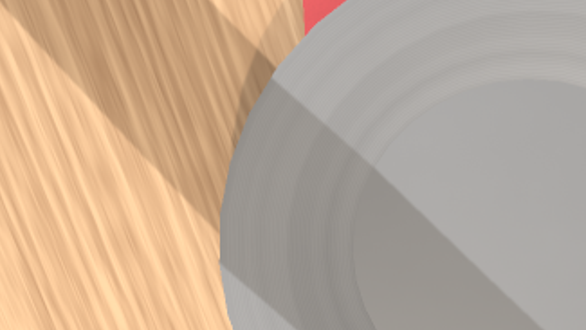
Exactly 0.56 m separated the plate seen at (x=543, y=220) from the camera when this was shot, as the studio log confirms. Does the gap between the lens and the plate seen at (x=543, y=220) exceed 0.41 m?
Yep
